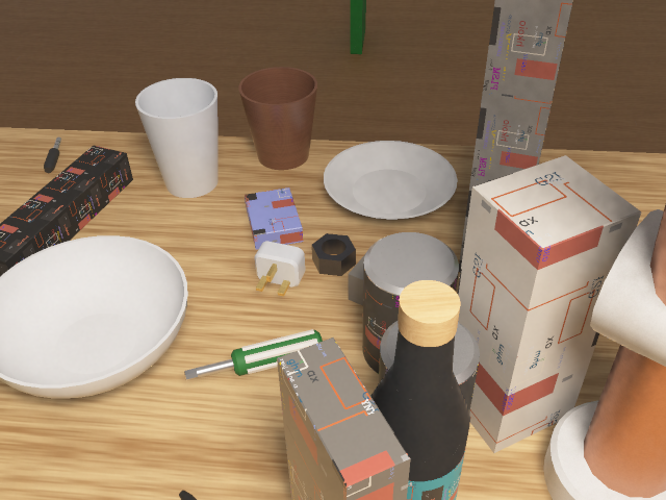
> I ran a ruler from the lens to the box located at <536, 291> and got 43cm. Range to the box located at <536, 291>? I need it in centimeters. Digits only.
43
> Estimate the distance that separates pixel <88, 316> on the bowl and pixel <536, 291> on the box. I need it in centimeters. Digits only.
41.6
